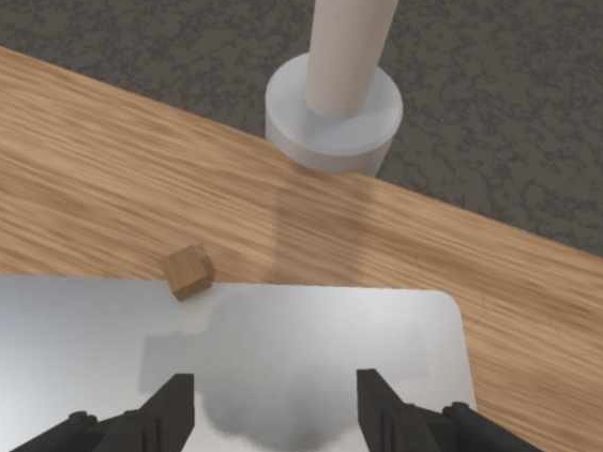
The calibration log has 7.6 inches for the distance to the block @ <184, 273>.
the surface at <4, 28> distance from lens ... 52.7 inches
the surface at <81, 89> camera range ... 10.4 inches
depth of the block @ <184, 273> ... 7.6 inches
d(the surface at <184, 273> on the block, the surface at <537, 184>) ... 51.4 inches
